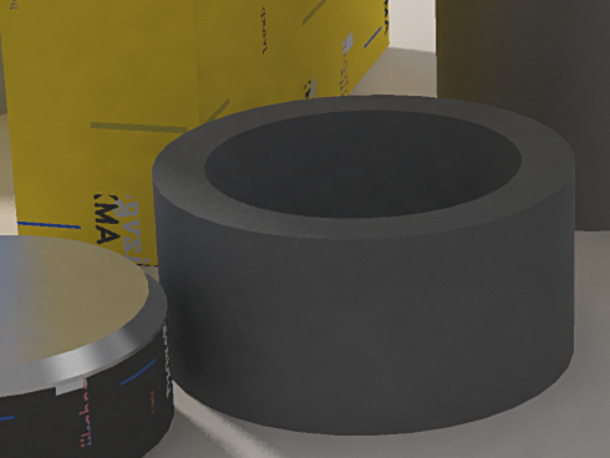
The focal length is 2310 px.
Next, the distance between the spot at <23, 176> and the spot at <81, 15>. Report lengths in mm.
50 mm
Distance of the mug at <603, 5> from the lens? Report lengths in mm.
613 mm
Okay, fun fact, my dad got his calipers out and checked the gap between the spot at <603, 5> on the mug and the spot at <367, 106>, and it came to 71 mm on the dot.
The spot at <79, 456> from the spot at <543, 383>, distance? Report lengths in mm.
116 mm
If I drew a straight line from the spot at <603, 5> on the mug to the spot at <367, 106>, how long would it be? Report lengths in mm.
71 mm
